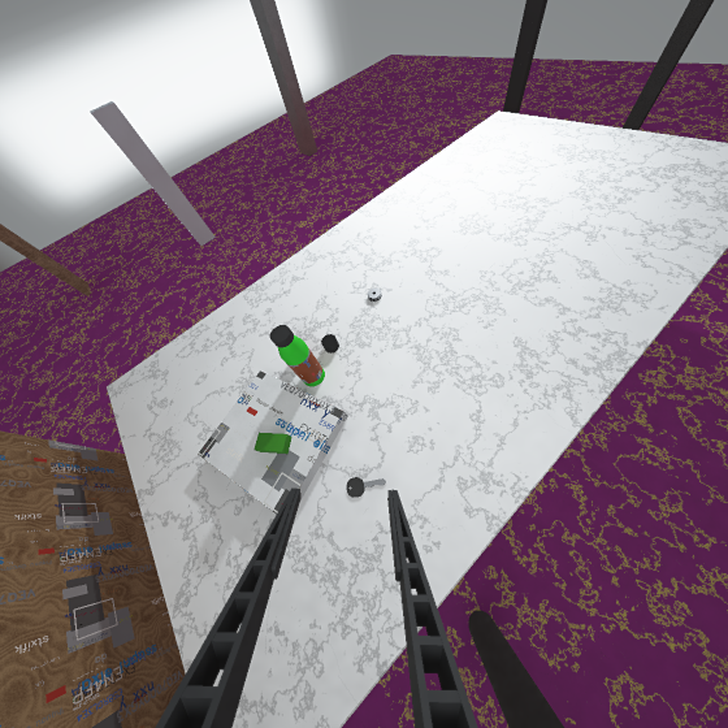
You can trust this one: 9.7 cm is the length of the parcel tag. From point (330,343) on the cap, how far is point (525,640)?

Around 116.6 cm.

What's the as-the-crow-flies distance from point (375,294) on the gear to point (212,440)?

That's roughly 39.4 cm.

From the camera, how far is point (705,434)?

Depth: 101 cm.

